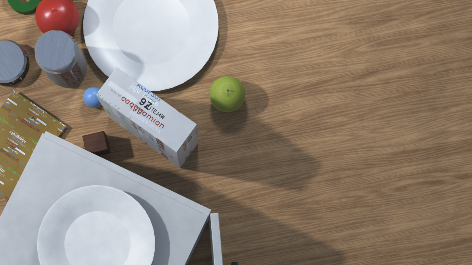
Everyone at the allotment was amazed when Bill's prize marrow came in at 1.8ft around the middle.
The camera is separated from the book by 5ft.
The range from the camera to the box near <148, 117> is 5ft.
